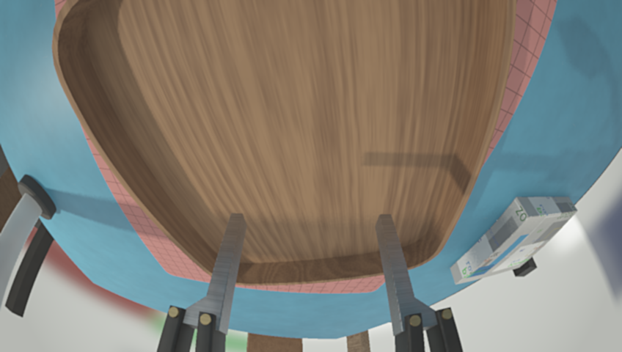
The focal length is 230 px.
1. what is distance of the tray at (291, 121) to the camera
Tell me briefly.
Approximately 140mm.
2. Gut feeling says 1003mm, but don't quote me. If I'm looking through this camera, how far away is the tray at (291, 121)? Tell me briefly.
140mm.
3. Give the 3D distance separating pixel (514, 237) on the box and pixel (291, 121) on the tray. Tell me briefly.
They're about 302mm apart.
